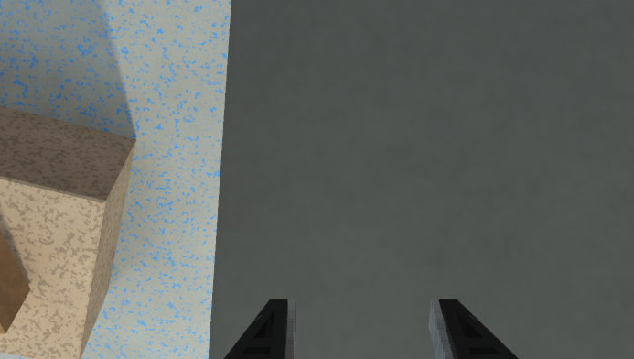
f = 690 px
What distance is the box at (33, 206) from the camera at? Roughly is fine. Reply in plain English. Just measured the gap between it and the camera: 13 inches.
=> Depth: 13 inches.
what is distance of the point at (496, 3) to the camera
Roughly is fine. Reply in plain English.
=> It's 14 inches away.
